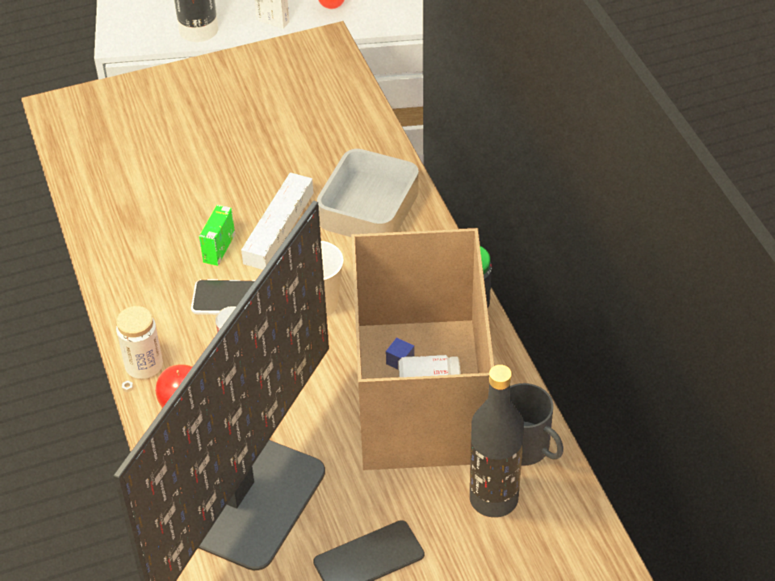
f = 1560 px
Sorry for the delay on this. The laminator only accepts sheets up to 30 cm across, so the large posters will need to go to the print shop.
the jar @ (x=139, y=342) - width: 6 cm
